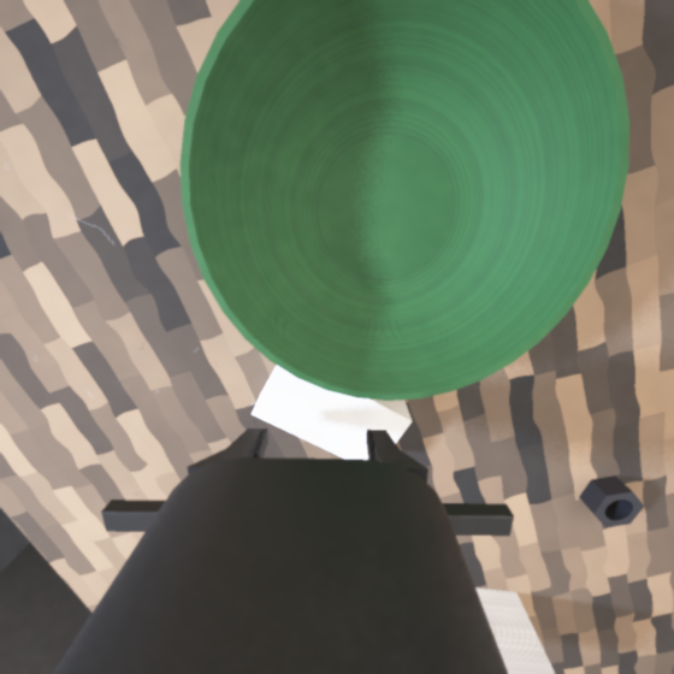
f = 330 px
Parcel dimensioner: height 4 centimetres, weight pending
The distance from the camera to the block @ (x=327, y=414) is 17 centimetres.
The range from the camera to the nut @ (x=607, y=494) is 20 centimetres.
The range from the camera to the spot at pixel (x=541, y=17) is 11 centimetres.
